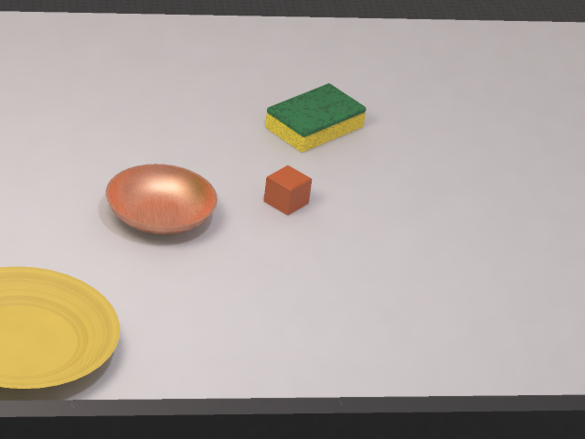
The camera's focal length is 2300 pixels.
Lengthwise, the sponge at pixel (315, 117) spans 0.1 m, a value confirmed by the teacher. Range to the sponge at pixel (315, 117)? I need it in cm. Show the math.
Real span ~ 10.0 cm (as stated)
Opposite edges: (274, 134), (355, 101)
Span in pixels = sqrt((355 - 274)**2 + (134 - 101)**2) = 87 px
Depth = focal length * real span / span in pixels = 2300 * 10.0 / 87 = 264.4 cm
